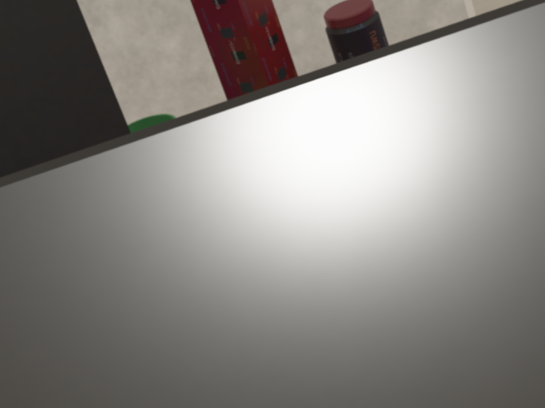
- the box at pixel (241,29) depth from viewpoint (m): 1.725
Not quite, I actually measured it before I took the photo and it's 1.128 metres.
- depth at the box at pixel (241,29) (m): 1.128
